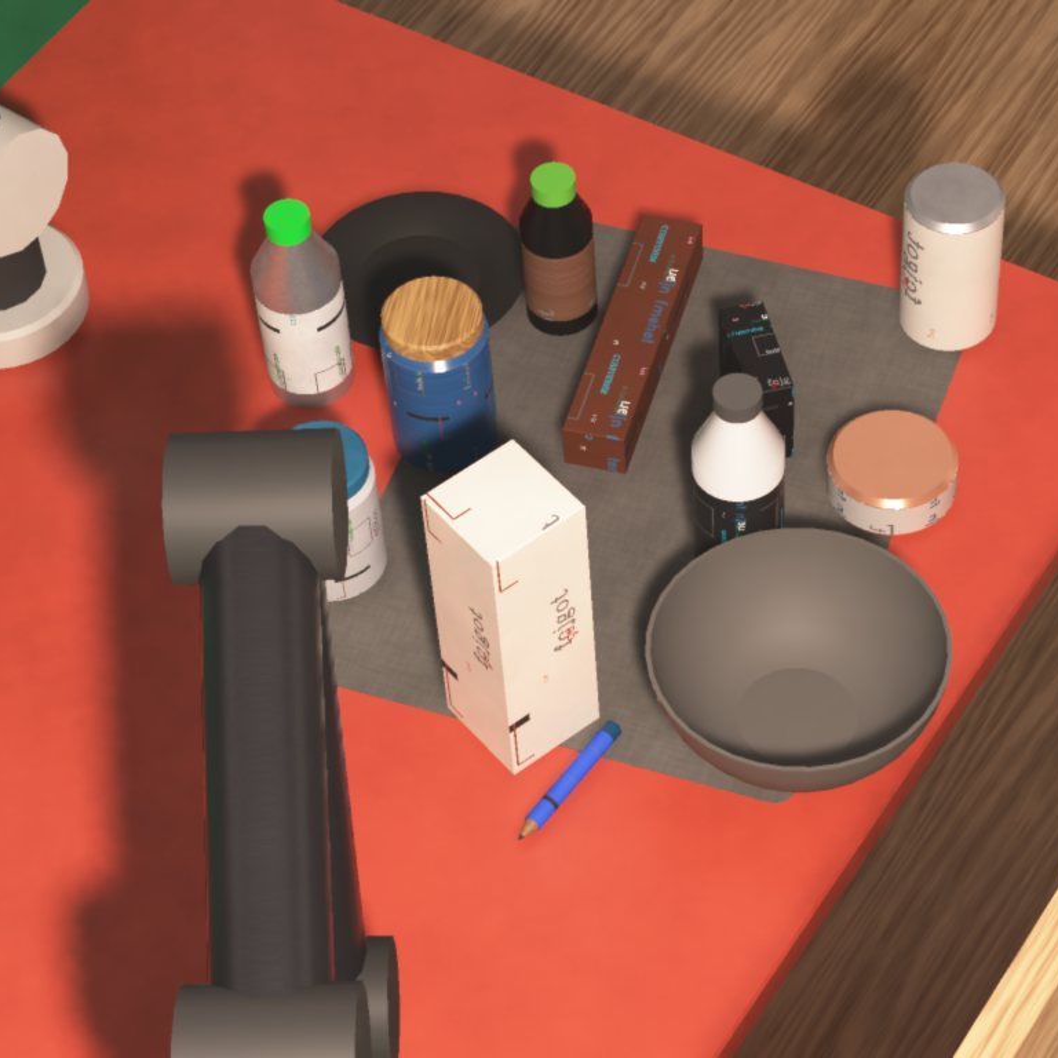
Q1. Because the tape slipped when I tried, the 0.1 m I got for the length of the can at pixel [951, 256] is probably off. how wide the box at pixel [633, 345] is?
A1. That'd be about 0.05 m.

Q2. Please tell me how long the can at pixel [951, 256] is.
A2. About 0.13 m, I think.

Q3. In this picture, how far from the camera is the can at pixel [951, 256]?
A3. Close to 2.12 m.

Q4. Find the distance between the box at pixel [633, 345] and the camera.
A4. It's about 2.17 m away.

